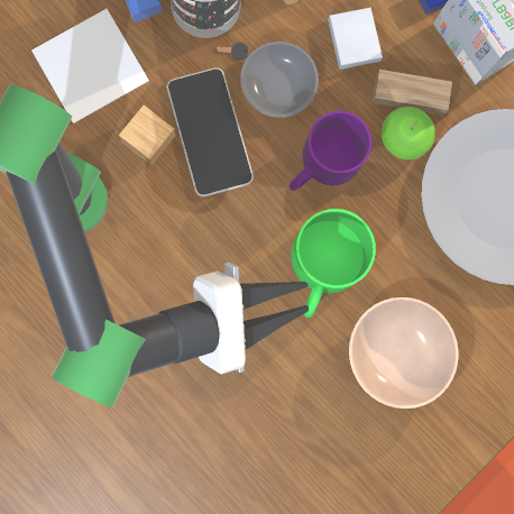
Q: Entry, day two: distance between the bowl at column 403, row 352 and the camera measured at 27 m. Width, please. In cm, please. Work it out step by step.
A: 27 m can't be right, so I'll go by the picture.
Depth ≈ 144.4 cm
Opposite edges: (349, 352), (457, 352)
Size in pixels = 457 - 349 = 108 px
Focal length ≈ 1240 px
Real size = depth * size in pixels / focal length = 144.4 * 108 / 1240 = 12.6 cm
